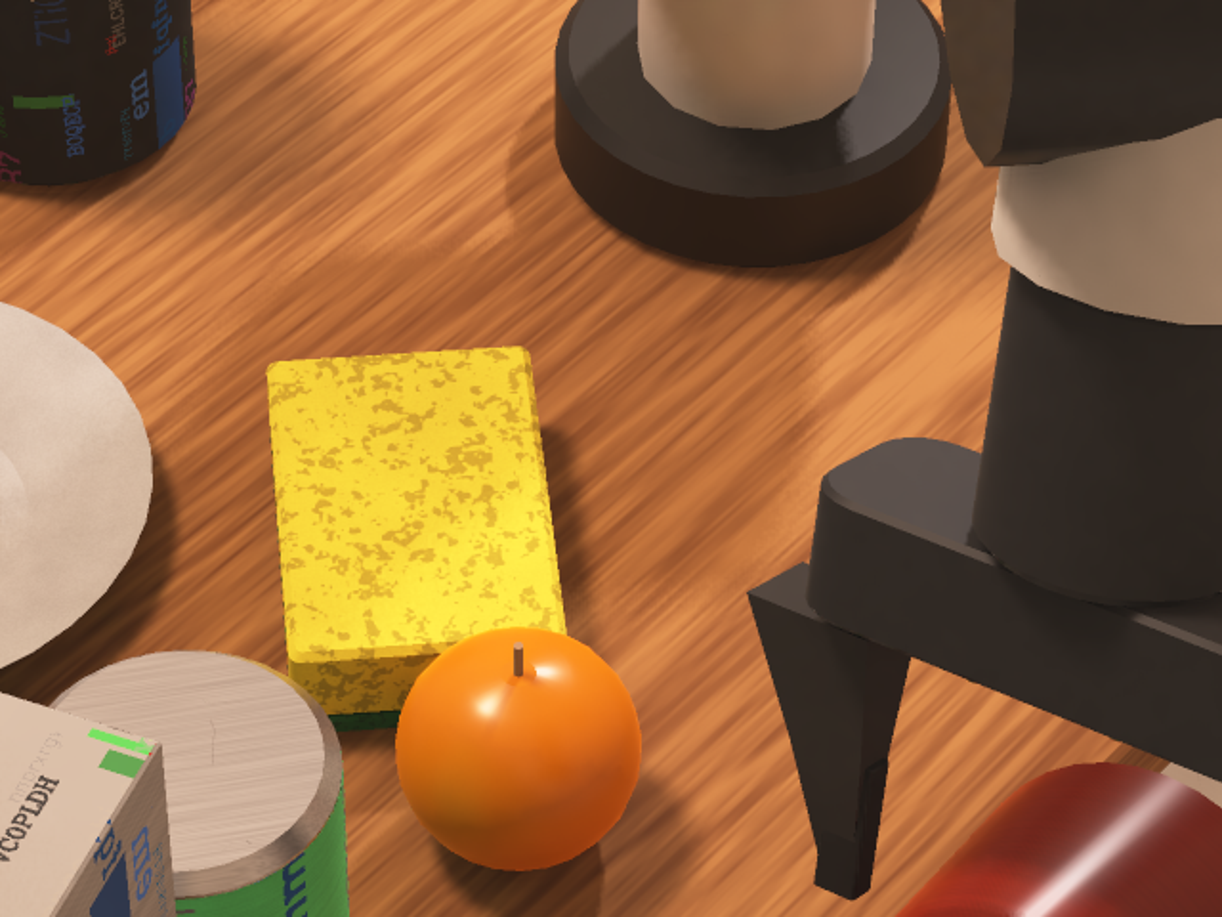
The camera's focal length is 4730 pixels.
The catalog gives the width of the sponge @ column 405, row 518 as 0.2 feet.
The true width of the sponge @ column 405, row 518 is 0.2 feet.
